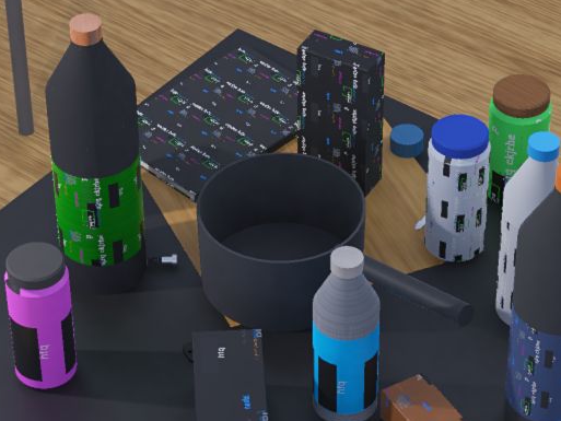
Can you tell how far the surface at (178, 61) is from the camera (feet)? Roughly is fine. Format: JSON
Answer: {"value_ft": 14}
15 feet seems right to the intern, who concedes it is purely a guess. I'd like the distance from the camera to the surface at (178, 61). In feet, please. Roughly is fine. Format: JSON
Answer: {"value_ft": 14}
